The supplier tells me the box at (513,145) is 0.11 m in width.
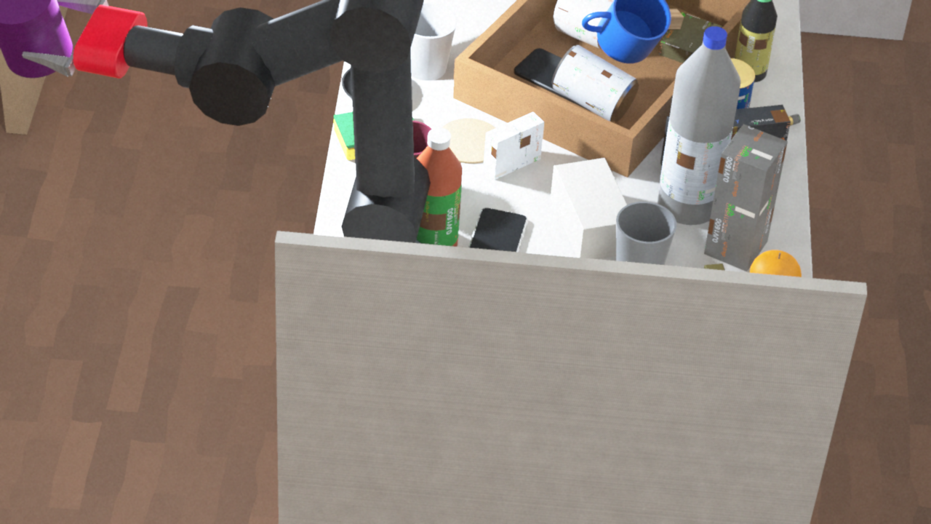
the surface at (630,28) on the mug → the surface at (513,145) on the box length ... 0.36 m
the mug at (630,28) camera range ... 4 m
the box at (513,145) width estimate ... 0.11 m
